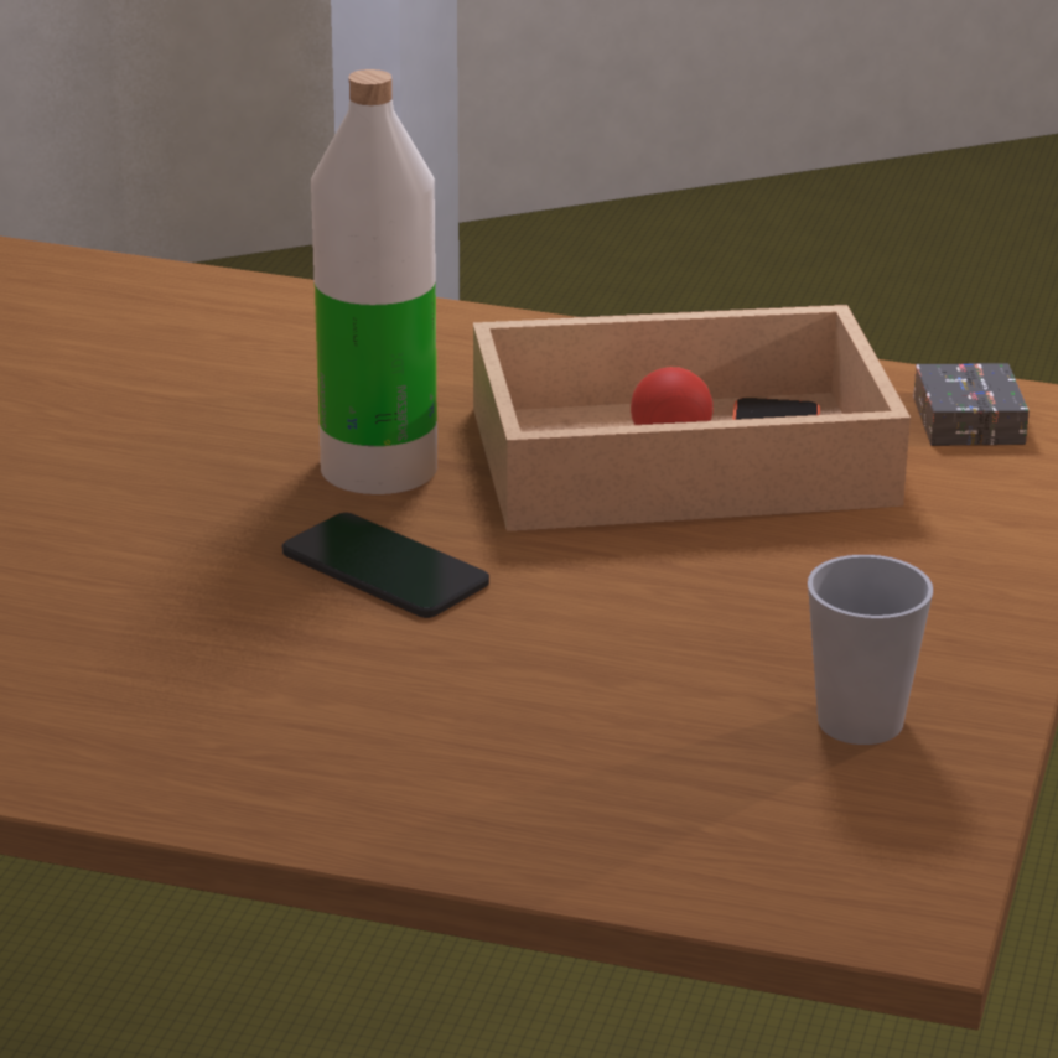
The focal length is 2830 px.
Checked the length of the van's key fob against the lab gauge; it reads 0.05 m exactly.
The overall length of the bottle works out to 0.3 m.
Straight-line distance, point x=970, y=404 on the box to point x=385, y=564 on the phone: 0.5 m.
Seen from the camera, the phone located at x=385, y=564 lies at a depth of 2 m.
